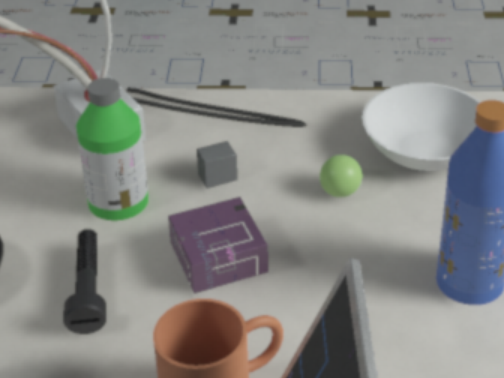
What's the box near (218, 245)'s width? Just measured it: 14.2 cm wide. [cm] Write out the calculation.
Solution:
Real span ≈ 14.2 cm, as given
No estimate is needed, so the answer is 14.2 cm.
